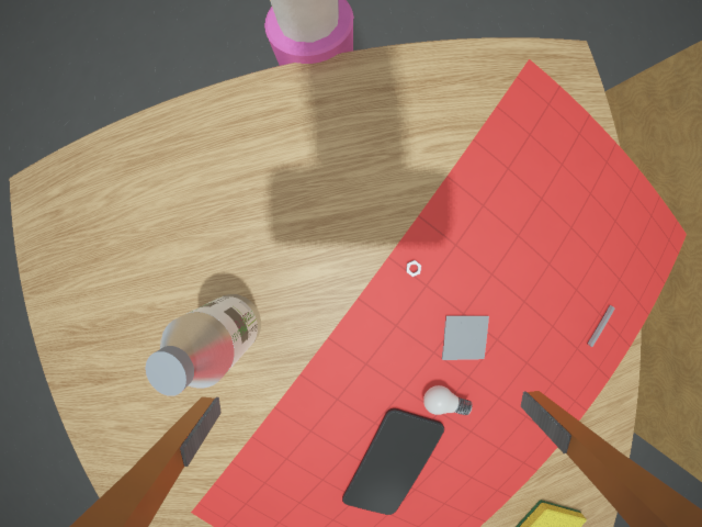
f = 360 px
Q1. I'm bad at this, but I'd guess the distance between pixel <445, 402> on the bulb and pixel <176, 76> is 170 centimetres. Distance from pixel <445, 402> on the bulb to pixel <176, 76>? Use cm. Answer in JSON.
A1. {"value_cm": 118.5}

